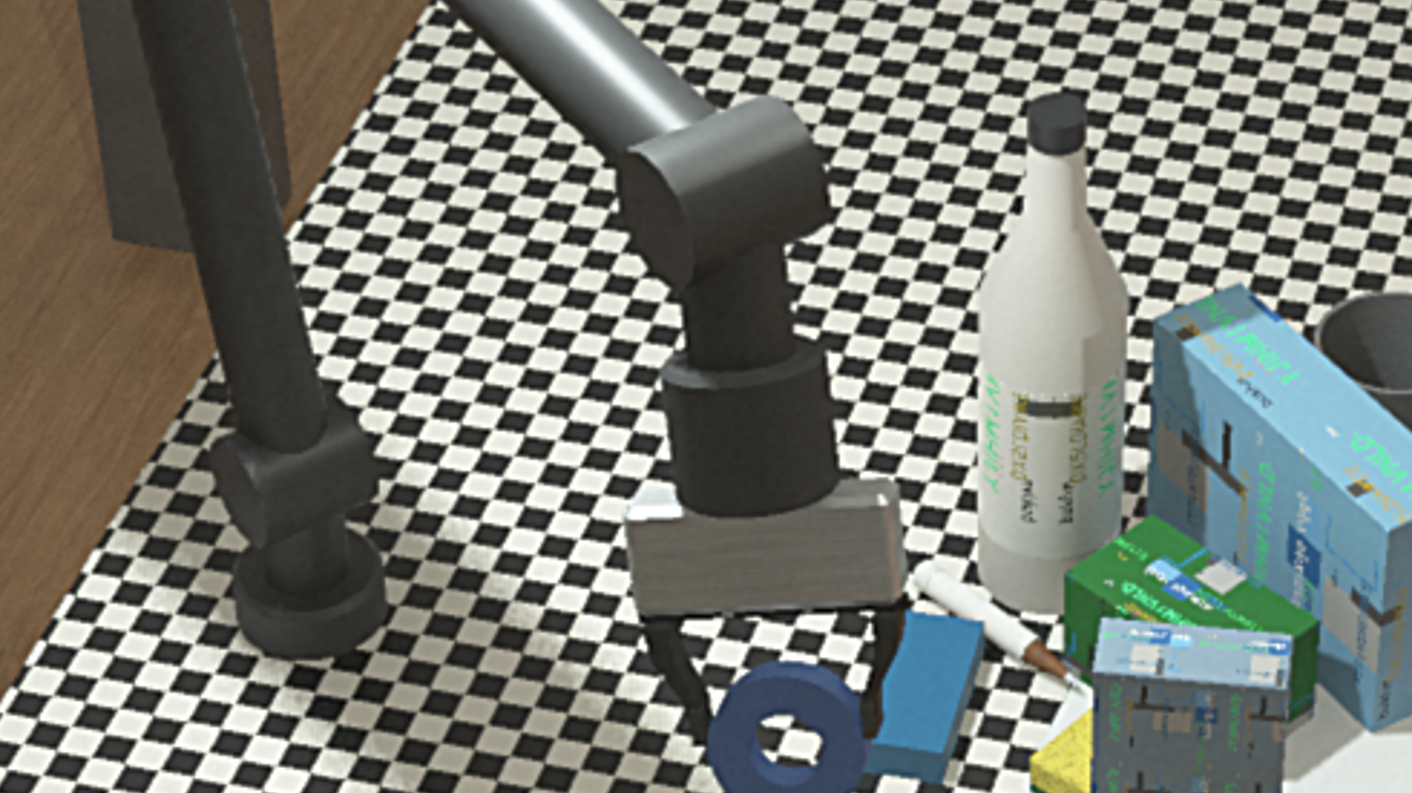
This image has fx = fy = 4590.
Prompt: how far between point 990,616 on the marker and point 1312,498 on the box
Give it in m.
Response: 0.19 m

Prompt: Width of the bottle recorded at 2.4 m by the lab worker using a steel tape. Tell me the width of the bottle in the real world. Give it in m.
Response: That 2.4 m doesn't fit this picture. I'd estimate 0.07 m.

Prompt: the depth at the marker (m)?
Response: 2.4 m

